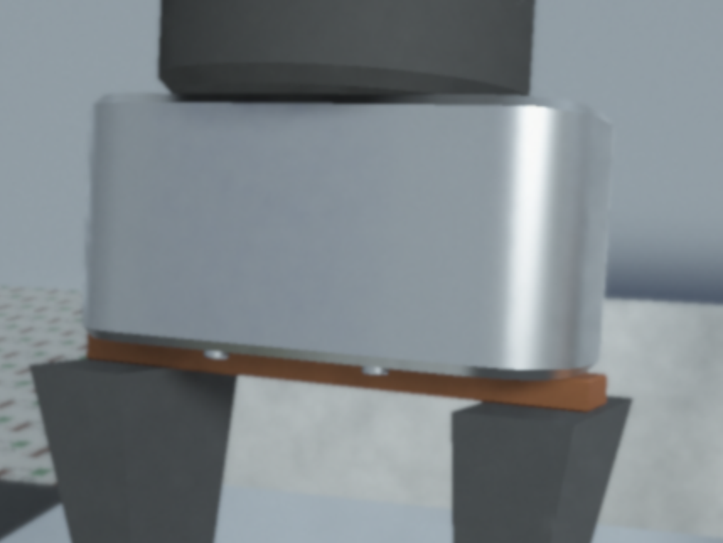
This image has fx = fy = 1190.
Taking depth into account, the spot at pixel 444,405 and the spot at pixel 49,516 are 461 millimetres apart.
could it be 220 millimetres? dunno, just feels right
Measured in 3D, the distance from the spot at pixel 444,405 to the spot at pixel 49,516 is 461 millimetres.
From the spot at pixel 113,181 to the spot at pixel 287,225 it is 40 millimetres.
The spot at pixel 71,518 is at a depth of 246 millimetres.
